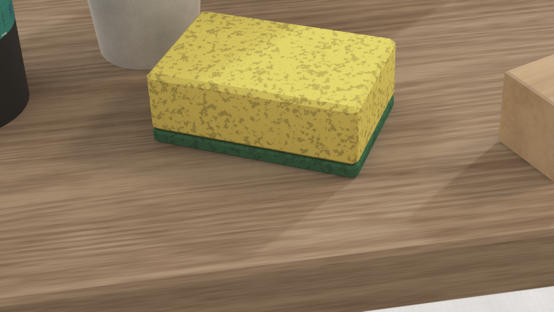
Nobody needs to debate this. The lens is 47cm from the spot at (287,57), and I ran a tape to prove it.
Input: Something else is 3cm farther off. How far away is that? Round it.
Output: 50cm
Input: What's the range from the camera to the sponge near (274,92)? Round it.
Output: approx. 45cm
